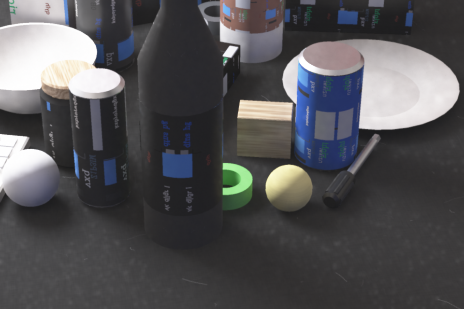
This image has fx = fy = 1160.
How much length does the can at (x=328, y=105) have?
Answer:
13.4 cm
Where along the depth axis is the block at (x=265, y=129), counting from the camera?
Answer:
121 cm
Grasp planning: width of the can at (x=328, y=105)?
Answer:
6.5 cm
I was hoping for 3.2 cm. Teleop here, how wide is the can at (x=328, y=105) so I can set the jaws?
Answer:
6.5 cm
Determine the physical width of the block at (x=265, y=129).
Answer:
5.6 cm
